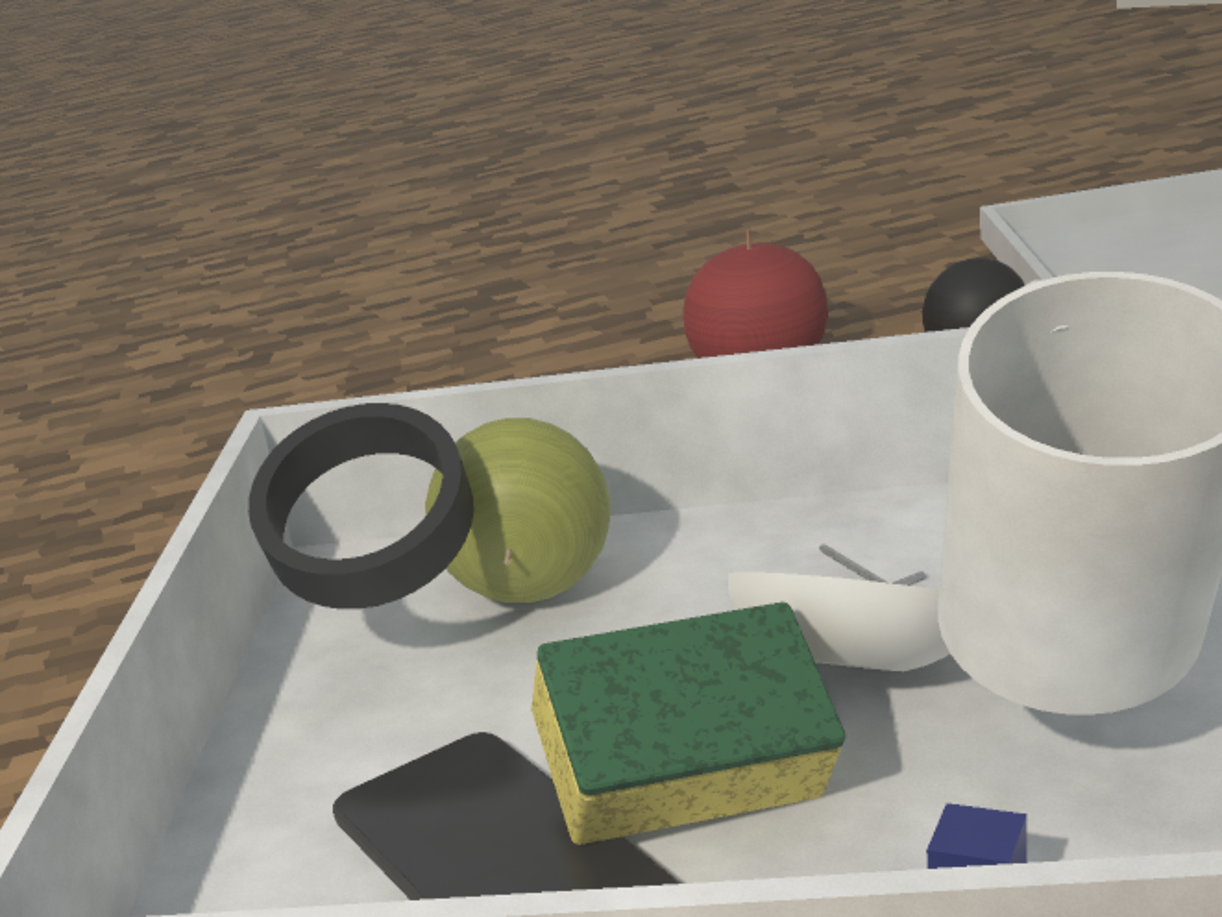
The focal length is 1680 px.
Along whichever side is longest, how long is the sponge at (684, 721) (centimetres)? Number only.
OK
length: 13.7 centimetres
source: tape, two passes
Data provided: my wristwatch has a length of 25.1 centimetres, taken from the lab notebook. 13.7
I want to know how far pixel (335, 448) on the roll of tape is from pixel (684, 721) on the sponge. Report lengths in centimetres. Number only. 32.5
